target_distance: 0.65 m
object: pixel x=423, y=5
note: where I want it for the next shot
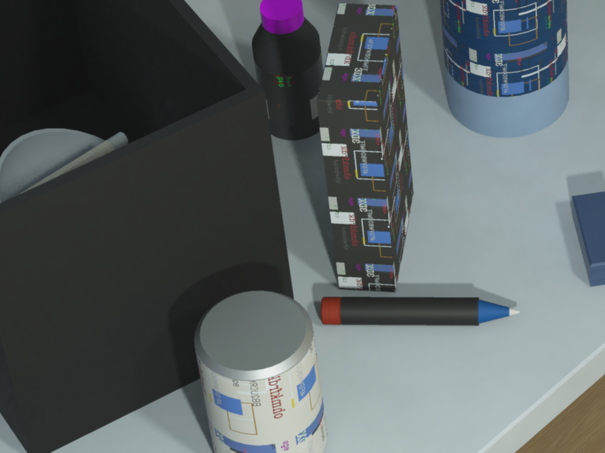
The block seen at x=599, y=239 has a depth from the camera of 1.79 m.
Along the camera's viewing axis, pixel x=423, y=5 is 2.01 m out.
